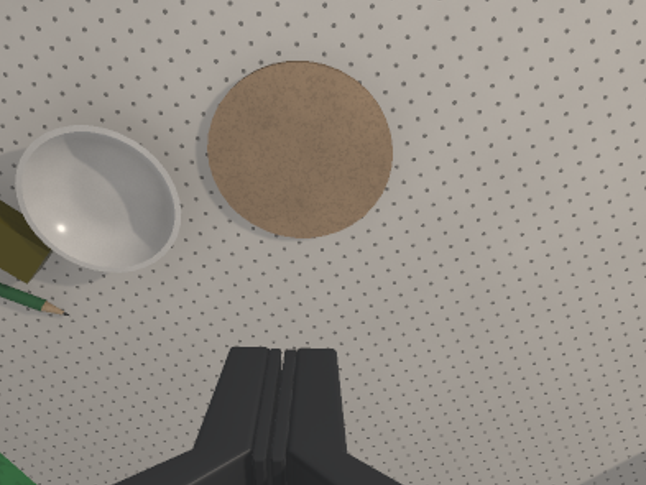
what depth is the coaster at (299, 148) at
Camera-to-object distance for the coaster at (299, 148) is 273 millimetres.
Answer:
The depth is 273 millimetres.
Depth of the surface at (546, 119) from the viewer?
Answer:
It's 265 millimetres away.
